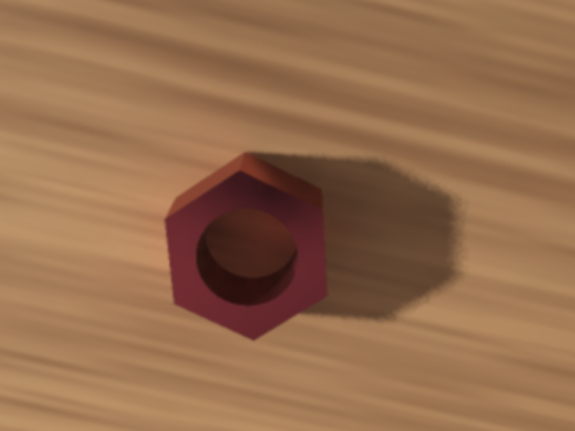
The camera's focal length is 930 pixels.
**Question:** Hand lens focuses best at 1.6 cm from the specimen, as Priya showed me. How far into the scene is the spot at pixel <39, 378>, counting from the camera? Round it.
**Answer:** 22 cm.

